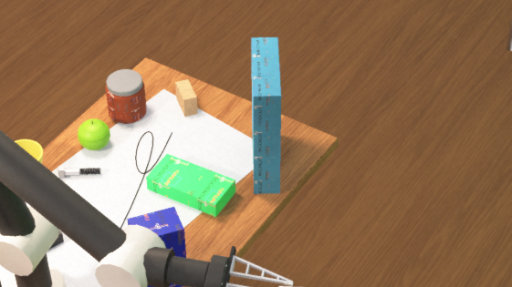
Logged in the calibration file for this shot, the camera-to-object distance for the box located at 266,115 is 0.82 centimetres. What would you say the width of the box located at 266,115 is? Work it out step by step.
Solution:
0.82 centimetres can't be right, so I'll go by the picture.
Distance ≈ 236.1 cm
Edges: (252, 115), (280, 115)
Apparent span = 280 − 252 = 28 px
Focal length ≈ 1160 px
Real span = distance × apparent span / focal length = 236.1 × 28 / 1160 = 5.7 cm
